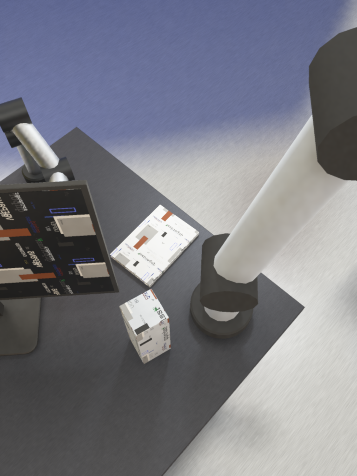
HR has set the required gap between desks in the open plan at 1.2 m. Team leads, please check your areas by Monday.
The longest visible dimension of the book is 0.19 m.
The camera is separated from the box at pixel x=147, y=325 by 0.81 m.
